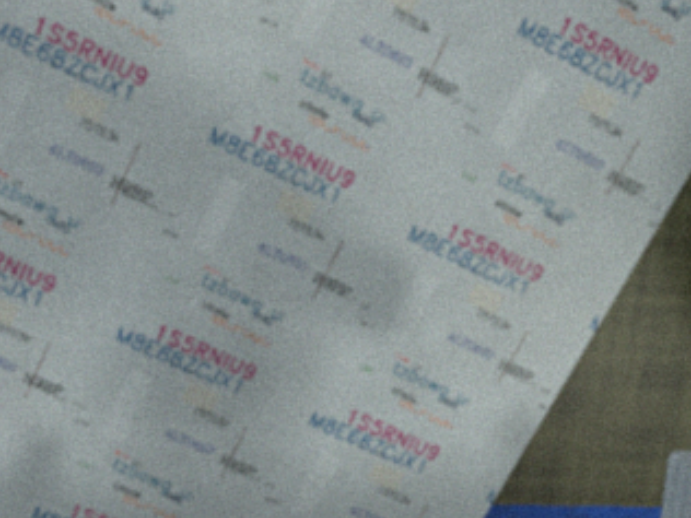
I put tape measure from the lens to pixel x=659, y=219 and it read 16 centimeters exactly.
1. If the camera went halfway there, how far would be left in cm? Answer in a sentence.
That would be 8 centimeters.
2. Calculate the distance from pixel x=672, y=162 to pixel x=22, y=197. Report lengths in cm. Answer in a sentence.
A string stretched from pixel x=672, y=162 to pixel x=22, y=197 would measure 14.6 centimeters.
